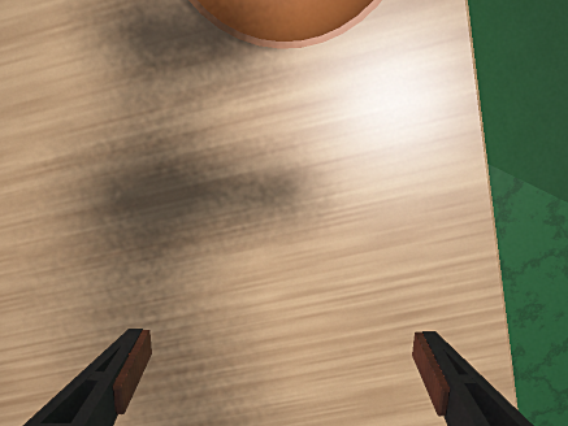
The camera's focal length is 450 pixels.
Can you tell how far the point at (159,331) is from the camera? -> ~29 cm
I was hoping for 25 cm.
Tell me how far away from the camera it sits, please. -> ~29 cm
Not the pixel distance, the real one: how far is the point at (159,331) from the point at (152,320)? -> ~1 cm
